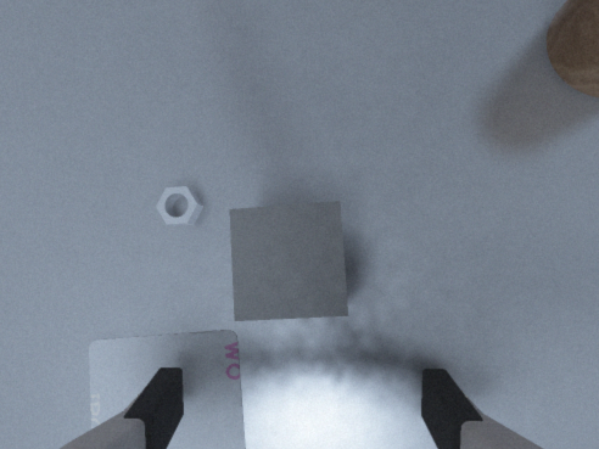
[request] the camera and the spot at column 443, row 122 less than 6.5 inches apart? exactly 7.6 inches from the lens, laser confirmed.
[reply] no
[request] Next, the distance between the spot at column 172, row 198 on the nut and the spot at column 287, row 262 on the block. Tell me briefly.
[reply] Straight line: 3.1 inches.
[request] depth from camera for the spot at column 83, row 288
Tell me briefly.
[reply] 8 inches.
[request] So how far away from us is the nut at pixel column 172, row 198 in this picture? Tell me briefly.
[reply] The depth is 7.8 inches.
